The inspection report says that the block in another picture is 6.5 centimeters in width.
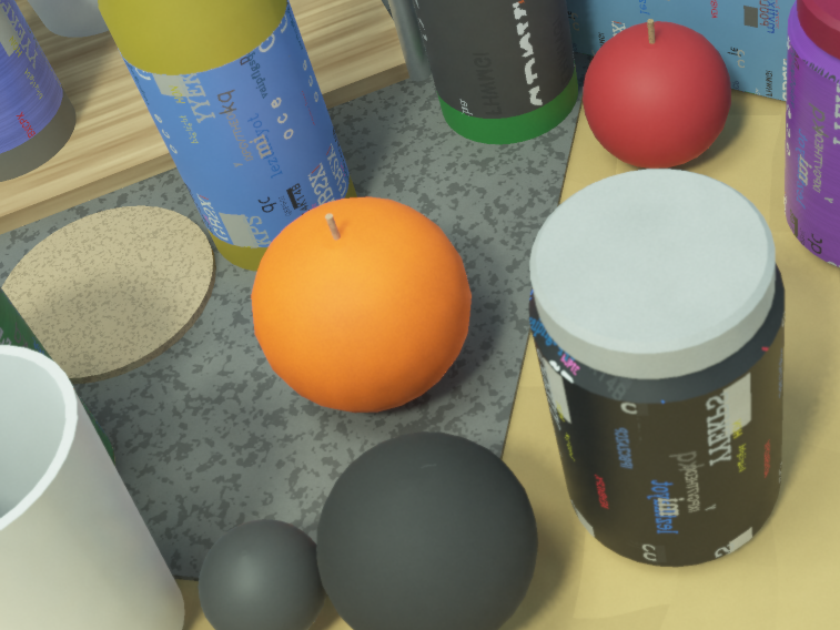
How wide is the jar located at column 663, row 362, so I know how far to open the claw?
6.7 centimeters
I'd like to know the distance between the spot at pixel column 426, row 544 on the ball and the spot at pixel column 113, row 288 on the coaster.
22.6 centimeters
